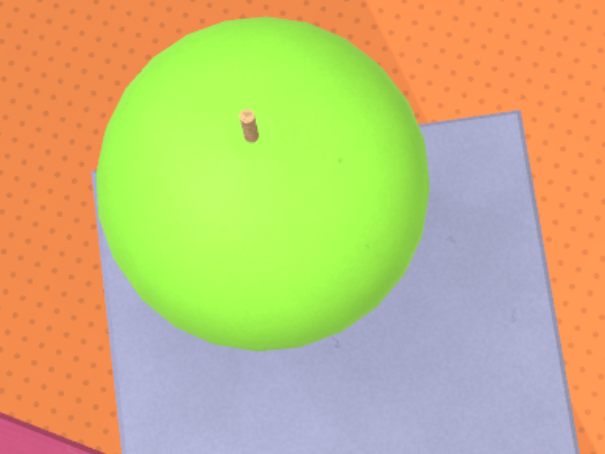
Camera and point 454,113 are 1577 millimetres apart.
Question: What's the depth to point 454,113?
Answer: 1577 millimetres

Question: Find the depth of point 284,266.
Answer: 320 millimetres

